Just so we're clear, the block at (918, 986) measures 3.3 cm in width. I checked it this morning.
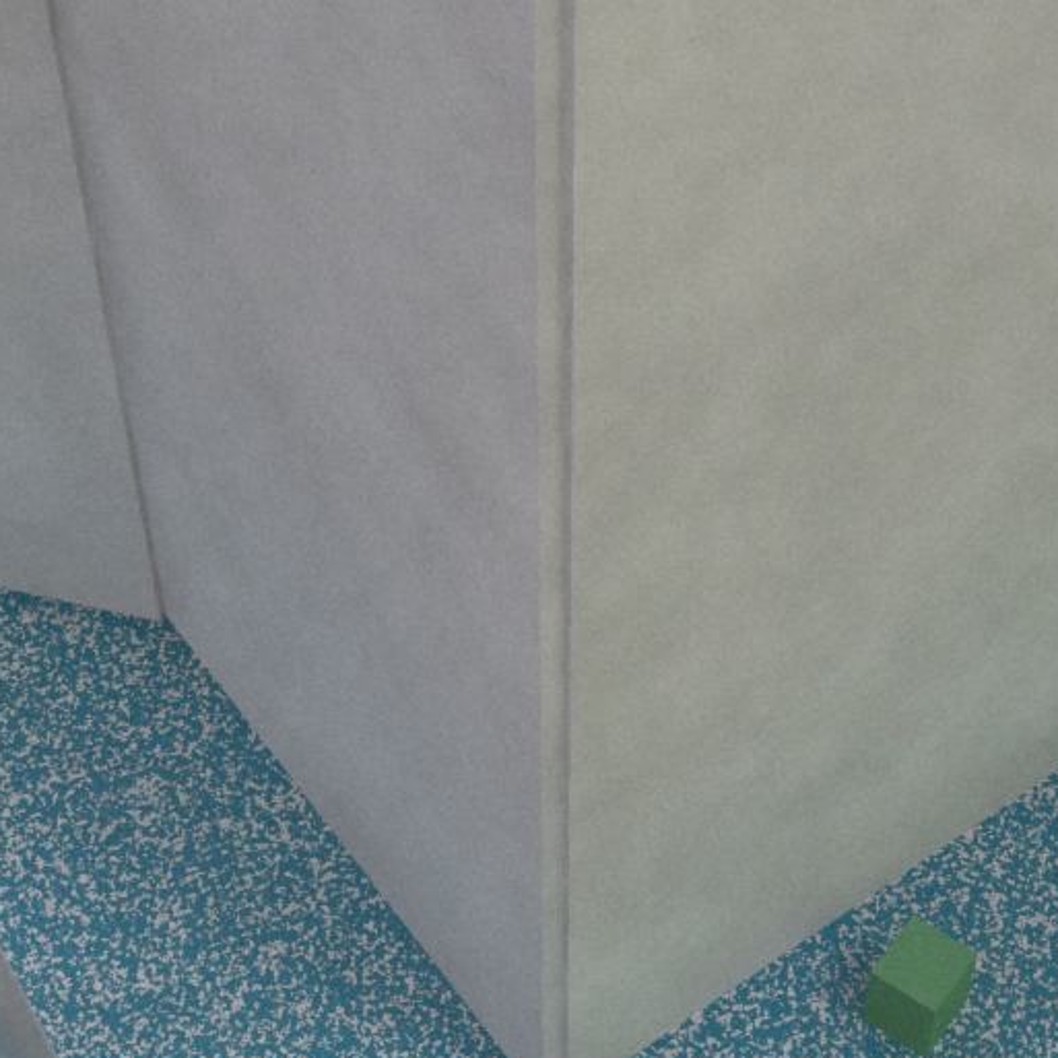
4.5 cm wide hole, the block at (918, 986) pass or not yes
